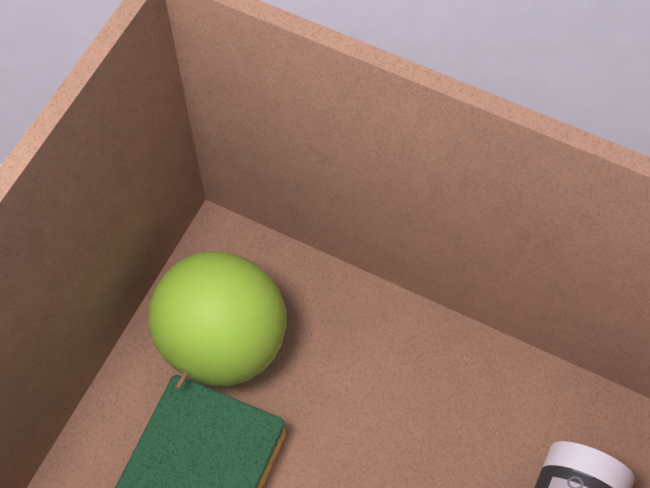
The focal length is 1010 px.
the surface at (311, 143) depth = 544 mm
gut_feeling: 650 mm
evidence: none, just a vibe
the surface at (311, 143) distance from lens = 544 mm
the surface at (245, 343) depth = 559 mm
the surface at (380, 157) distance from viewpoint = 524 mm
